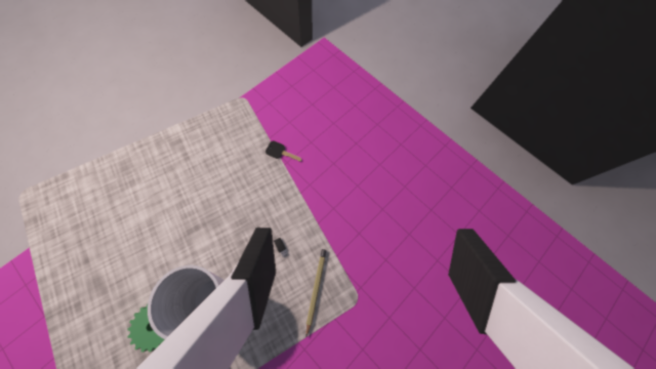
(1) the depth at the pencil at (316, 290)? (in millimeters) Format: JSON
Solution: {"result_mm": 360}
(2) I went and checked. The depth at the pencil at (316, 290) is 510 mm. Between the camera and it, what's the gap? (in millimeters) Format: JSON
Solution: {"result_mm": 510}
